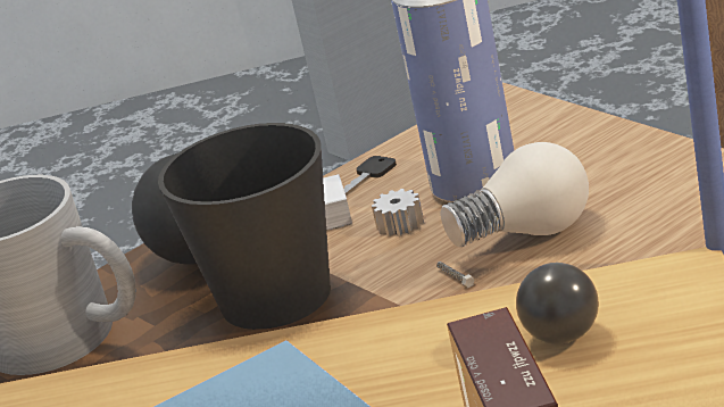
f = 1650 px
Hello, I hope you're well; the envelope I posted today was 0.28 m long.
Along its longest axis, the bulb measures 0.074 m.
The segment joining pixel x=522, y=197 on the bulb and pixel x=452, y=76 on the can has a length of 0.084 m.
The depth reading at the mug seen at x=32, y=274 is 0.897 m.
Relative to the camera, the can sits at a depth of 0.929 m.
